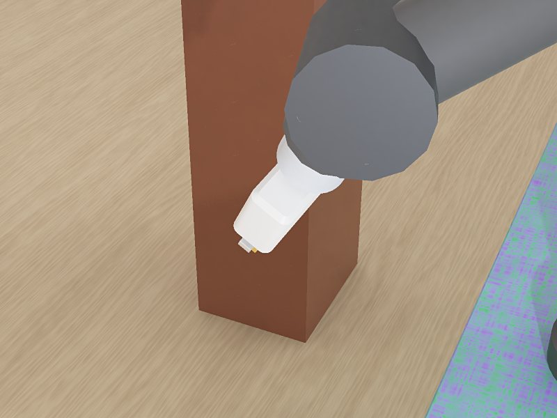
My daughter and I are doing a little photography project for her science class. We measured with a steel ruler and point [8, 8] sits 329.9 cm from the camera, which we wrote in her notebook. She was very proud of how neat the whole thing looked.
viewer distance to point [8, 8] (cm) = 329.9
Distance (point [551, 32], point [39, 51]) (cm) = 263
